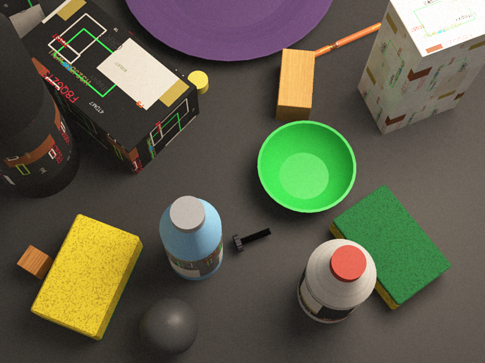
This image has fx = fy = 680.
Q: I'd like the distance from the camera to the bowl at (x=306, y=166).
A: Around 75.2cm.
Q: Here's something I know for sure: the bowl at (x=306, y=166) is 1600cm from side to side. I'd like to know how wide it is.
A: About 10.3cm, going by the photo. Is 1600cm a typo?
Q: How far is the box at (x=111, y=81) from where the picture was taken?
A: Around 71.5cm.
